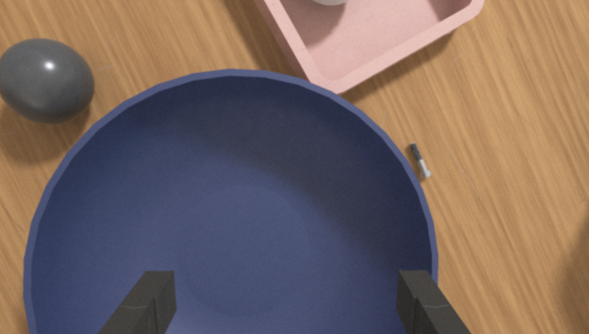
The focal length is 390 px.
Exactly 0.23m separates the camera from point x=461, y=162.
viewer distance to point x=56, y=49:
0.172m
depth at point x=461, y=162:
0.23m
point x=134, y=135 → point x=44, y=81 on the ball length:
0.043m
